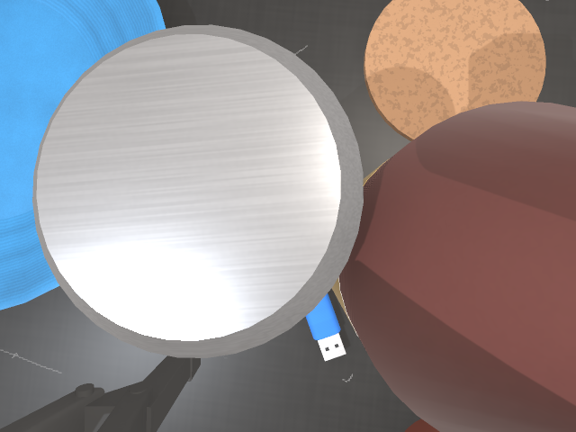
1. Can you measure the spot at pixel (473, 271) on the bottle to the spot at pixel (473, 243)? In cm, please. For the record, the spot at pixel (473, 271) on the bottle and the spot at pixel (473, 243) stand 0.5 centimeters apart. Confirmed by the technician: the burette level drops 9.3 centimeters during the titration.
0.5
